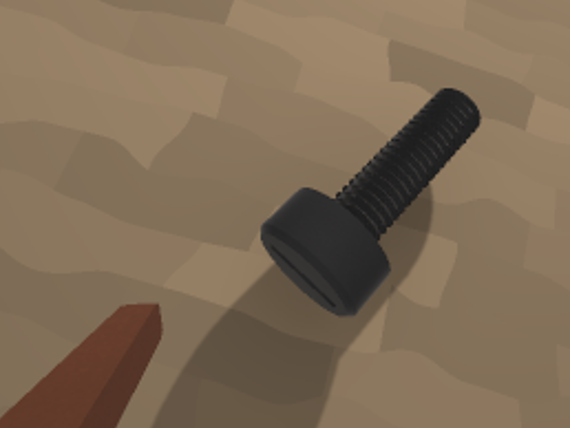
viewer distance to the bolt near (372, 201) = 15.8 cm
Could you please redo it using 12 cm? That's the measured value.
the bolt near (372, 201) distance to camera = 12 cm
